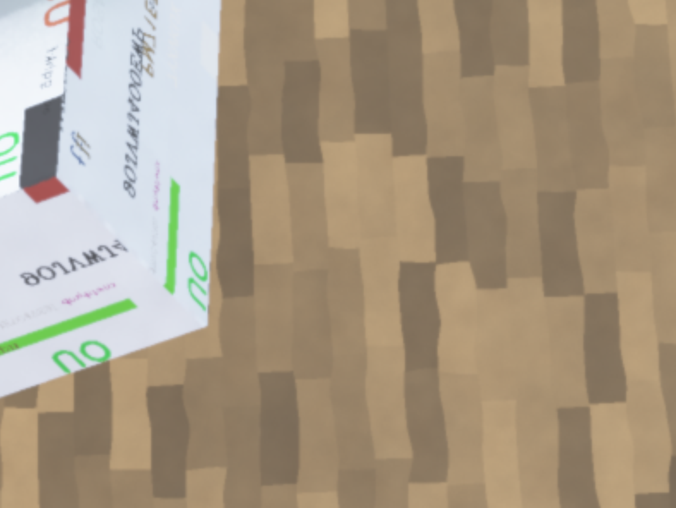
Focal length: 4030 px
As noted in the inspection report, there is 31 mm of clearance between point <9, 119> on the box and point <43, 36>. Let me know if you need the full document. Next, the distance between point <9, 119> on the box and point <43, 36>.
31 mm
